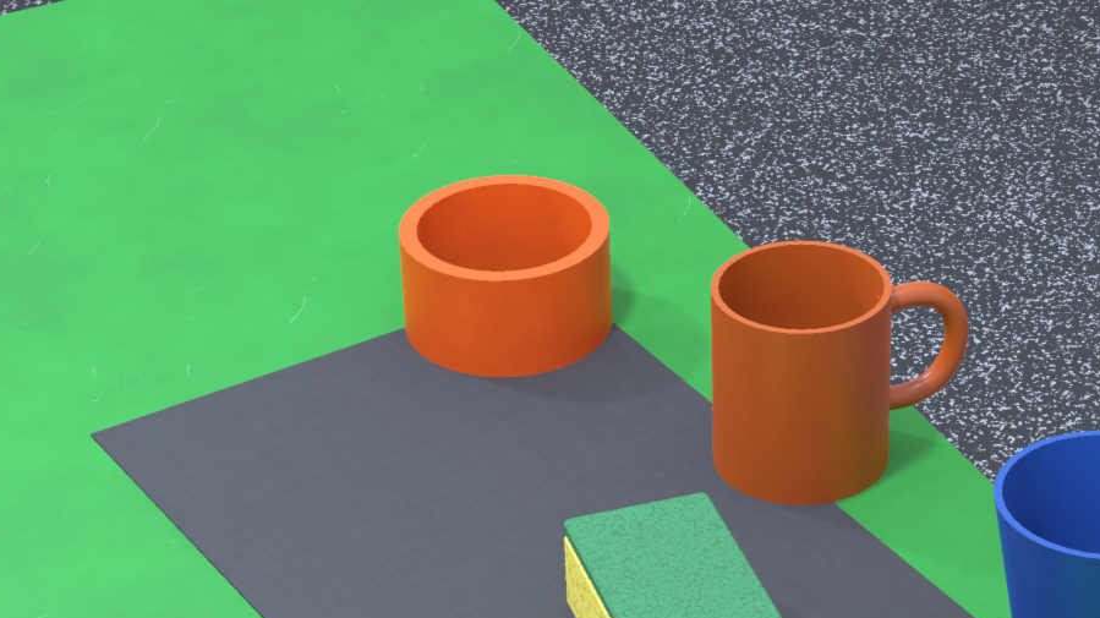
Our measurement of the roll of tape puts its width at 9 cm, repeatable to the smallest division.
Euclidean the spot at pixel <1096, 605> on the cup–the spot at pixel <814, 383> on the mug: 19 cm
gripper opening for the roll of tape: 9 cm
